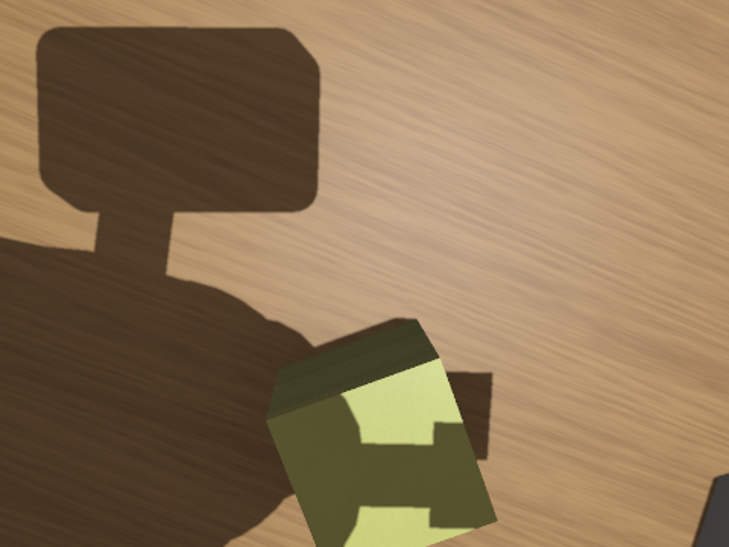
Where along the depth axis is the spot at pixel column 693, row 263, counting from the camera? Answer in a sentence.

The camera sees the spot at pixel column 693, row 263 at a depth of 178 millimetres.

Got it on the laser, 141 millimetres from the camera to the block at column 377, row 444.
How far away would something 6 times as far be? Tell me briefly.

Going by the figure you gave, it's 846 millimetres.

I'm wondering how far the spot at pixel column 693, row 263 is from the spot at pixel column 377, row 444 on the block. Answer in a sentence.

Between the spot at pixel column 377, row 444 on the block and the spot at pixel column 693, row 263, the distance is 98 millimetres.

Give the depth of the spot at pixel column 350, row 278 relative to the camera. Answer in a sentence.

In camera coordinates, the spot at pixel column 350, row 278 has a depth of 174 millimetres.

